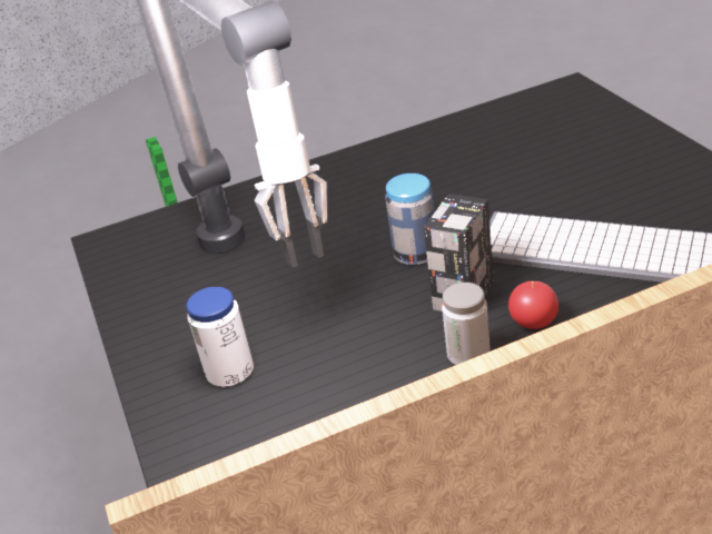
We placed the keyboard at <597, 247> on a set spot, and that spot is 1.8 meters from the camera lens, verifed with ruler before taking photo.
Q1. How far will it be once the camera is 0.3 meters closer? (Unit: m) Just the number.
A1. 1.5

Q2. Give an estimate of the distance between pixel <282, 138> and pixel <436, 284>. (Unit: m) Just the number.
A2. 0.41

